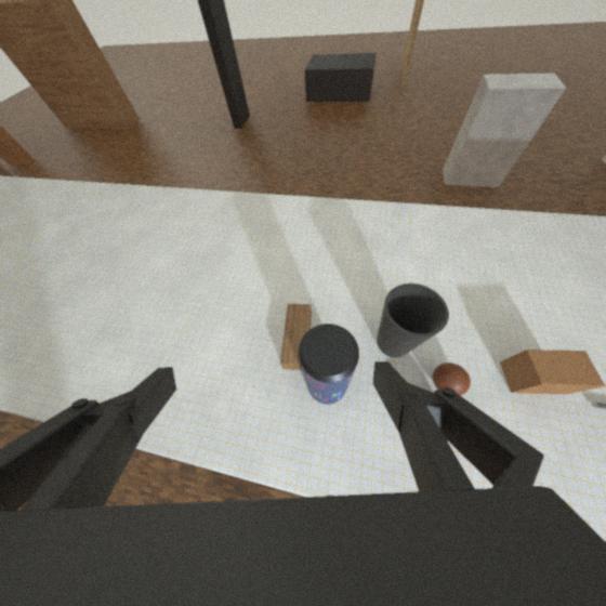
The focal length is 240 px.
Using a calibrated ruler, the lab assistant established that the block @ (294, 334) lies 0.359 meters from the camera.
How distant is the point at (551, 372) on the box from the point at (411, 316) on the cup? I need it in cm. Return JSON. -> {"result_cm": 16.4}
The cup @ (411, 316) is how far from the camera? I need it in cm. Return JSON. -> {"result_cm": 34.2}
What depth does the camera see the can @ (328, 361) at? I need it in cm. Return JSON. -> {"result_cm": 21.9}
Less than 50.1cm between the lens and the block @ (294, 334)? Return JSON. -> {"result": true}
